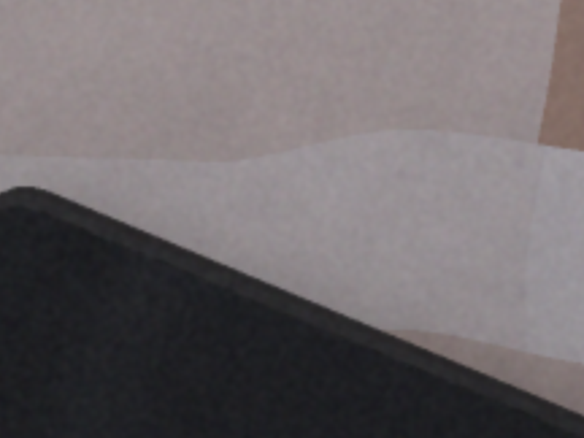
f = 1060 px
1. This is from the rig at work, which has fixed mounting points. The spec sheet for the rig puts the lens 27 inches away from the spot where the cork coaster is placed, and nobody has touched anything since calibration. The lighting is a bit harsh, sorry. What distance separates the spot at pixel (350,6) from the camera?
Approximately 7.3 inches.
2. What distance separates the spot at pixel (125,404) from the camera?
The spot at pixel (125,404) sits about 7.9 inches away.
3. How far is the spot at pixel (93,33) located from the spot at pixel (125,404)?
Around 2.7 inches.
